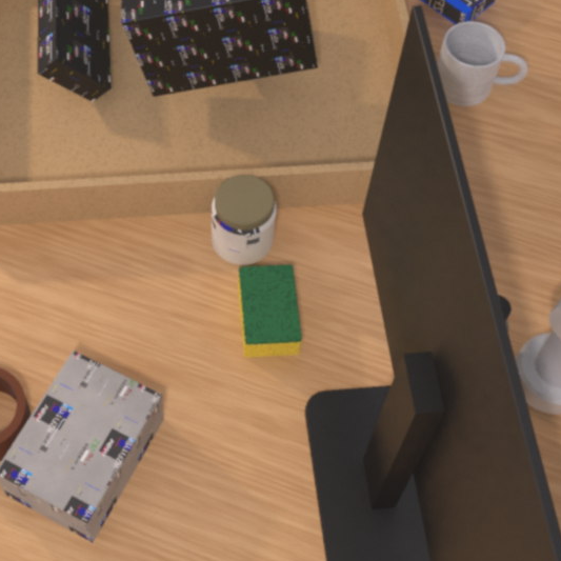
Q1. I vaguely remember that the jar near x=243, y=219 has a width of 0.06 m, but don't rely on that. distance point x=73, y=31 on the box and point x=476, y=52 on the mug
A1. 0.54 m.

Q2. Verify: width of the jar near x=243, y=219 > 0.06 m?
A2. Yes.

